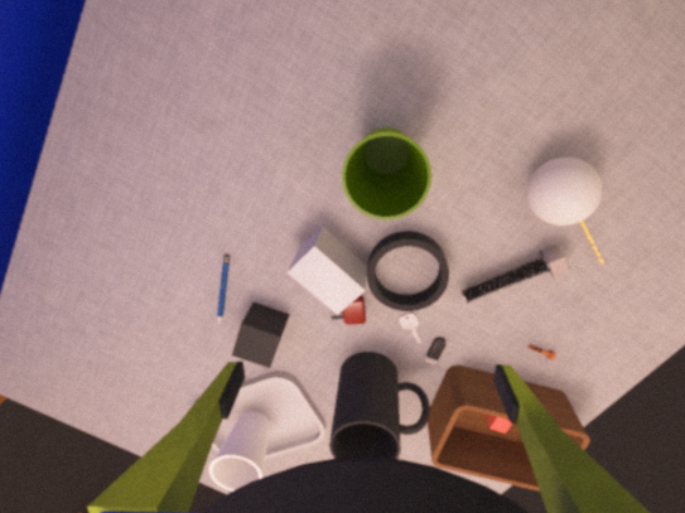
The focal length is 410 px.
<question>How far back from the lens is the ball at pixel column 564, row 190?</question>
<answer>363 mm</answer>
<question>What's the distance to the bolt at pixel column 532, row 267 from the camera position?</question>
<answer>442 mm</answer>
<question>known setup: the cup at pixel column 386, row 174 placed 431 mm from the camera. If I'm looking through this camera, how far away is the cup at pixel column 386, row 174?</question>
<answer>431 mm</answer>
